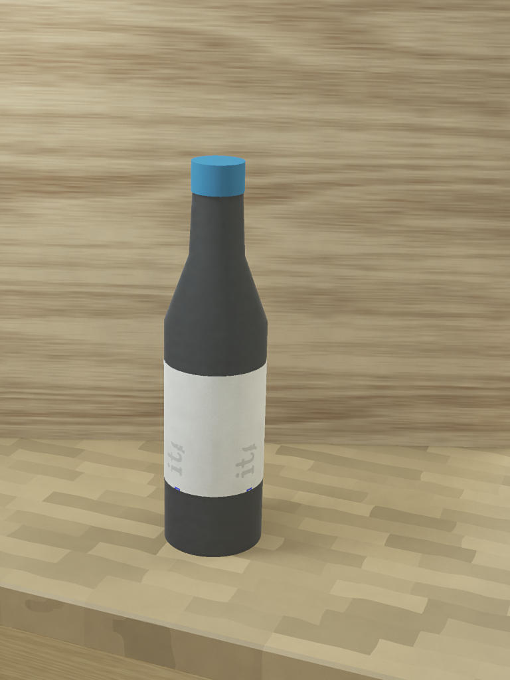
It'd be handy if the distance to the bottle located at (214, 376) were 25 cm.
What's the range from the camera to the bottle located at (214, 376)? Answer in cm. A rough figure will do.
About 63 cm.
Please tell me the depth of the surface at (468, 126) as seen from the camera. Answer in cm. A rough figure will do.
About 75 cm.
